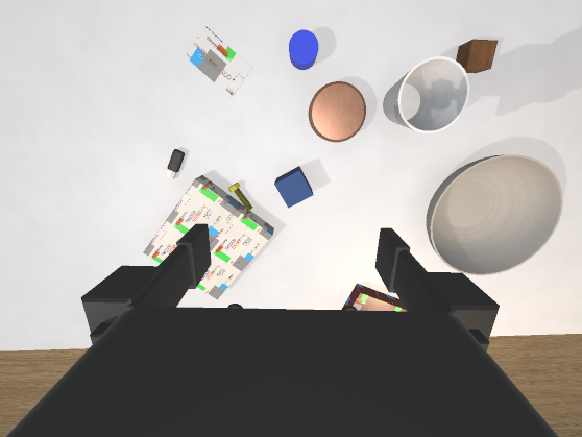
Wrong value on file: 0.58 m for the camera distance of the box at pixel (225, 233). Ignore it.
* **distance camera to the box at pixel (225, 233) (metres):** 0.43
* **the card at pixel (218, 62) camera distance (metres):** 0.37
